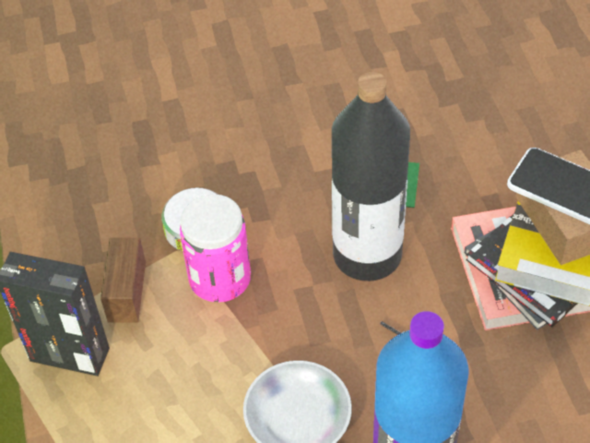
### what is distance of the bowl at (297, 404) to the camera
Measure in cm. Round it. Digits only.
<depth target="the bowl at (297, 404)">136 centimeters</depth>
136

